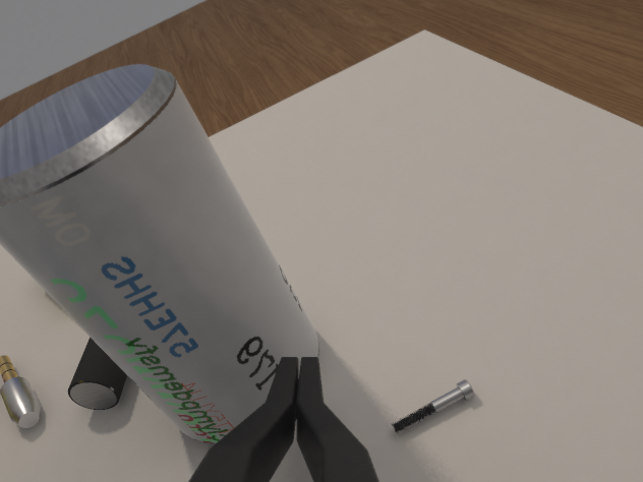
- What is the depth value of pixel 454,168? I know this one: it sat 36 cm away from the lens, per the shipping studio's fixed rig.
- 36 cm
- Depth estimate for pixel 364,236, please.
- 34 cm
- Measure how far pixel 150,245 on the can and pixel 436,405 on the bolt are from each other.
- 13.5 cm
